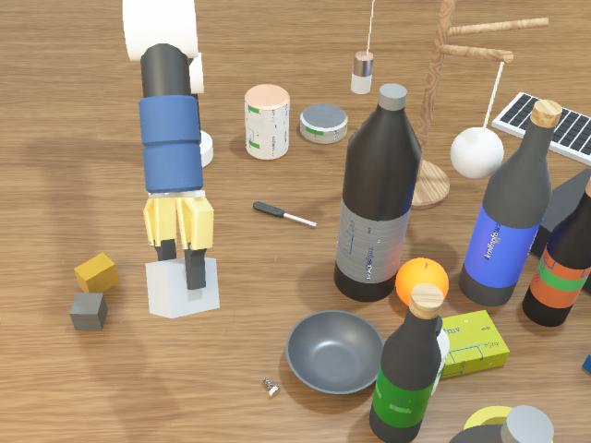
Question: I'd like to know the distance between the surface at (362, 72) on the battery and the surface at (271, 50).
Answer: 598 mm

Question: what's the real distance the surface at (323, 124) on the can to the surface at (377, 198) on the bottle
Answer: 404 mm

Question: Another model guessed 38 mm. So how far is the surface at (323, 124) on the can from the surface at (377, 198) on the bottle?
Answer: 404 mm

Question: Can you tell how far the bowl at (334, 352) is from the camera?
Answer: 825 mm

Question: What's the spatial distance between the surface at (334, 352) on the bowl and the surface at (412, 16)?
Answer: 980 mm

